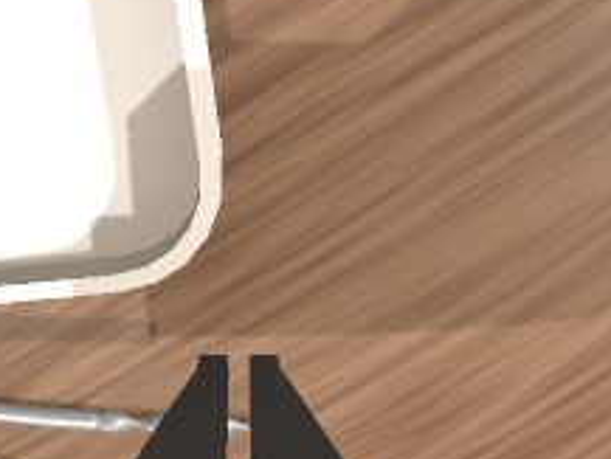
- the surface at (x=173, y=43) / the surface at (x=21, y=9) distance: 3 cm.
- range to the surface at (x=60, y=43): 12 cm.
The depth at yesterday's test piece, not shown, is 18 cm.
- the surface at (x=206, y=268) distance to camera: 15 cm.
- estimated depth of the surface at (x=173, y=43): 12 cm.
